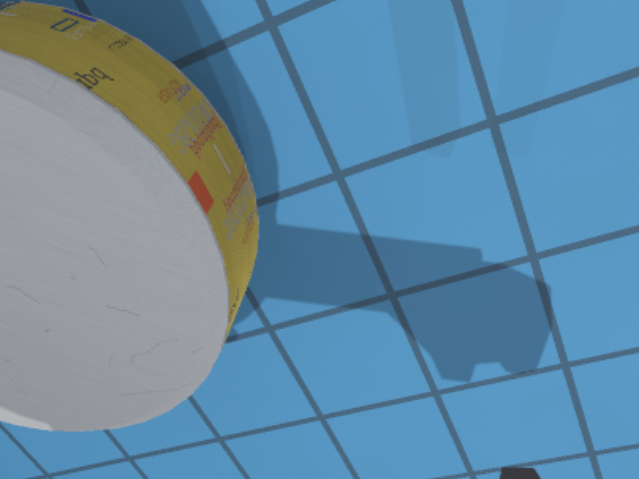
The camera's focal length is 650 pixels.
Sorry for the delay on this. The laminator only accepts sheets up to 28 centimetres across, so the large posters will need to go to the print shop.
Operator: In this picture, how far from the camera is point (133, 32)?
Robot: Roughly 12.9 centimetres.
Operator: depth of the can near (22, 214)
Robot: Roughly 11.1 centimetres.
